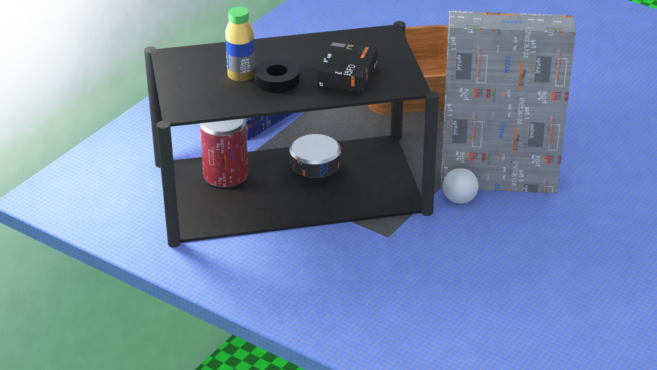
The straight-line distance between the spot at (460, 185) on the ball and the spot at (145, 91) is 0.73 meters.
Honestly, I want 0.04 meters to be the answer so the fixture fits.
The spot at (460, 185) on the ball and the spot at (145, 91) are 0.73 meters apart.
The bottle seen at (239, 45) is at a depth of 2.08 meters.
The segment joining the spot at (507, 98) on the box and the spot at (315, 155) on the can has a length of 0.33 meters.
